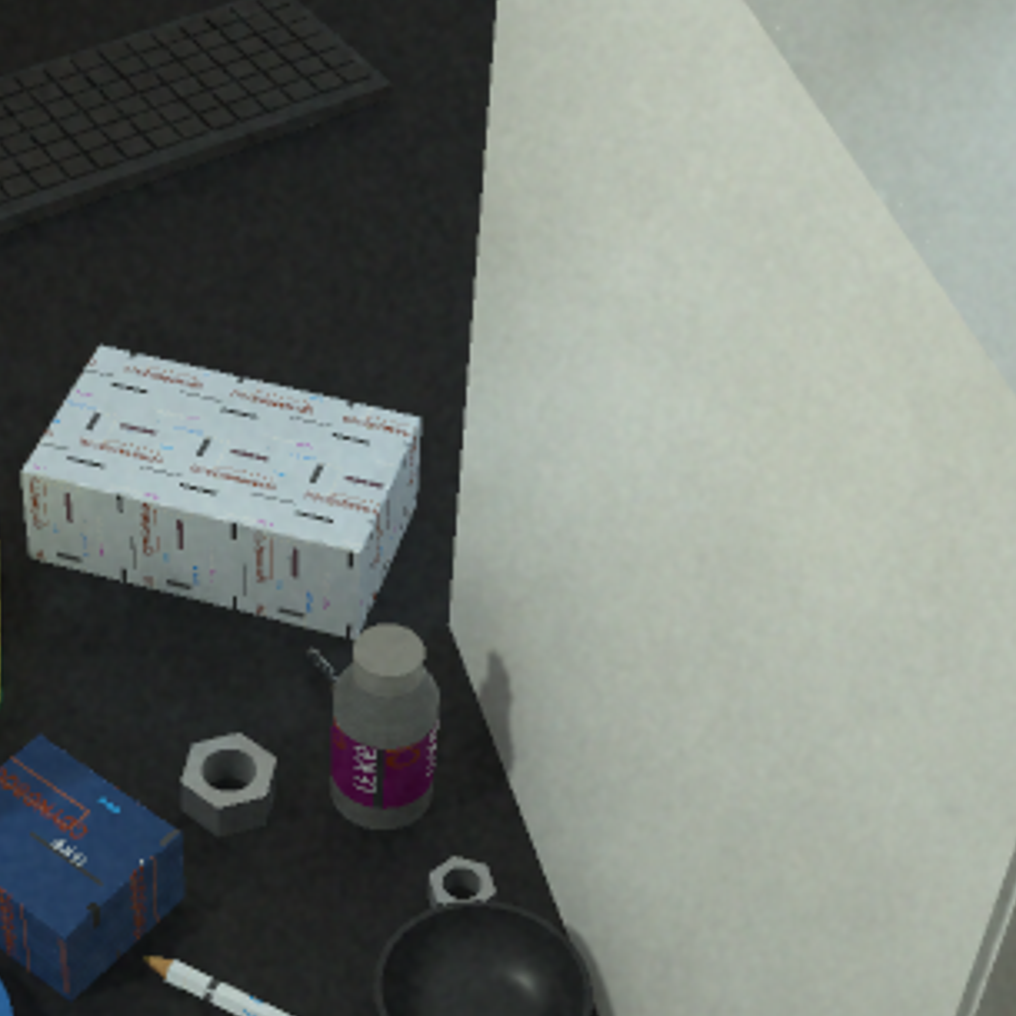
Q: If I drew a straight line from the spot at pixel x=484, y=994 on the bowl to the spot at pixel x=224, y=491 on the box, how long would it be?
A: 273 mm
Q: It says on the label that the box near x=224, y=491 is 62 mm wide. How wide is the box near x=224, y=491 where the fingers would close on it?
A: 62 mm
